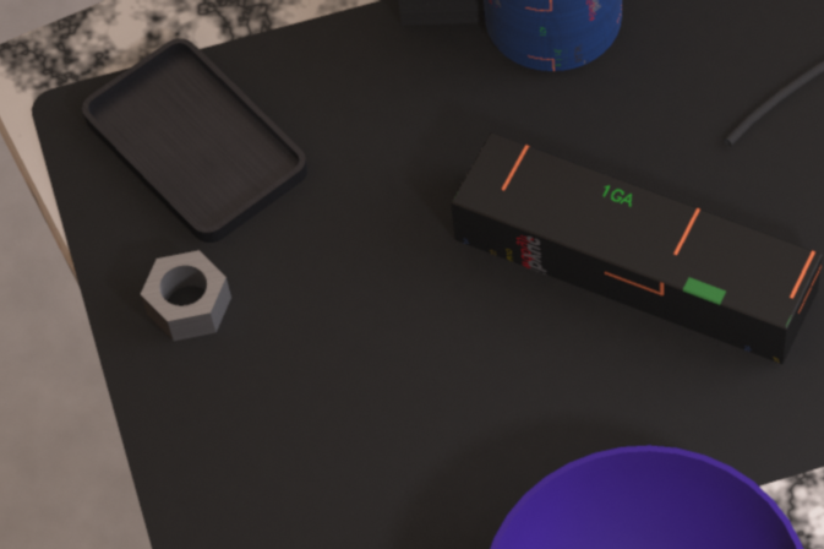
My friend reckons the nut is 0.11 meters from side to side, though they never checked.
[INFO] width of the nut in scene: 0.04 meters.
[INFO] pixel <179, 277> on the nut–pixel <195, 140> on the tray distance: 0.09 meters.
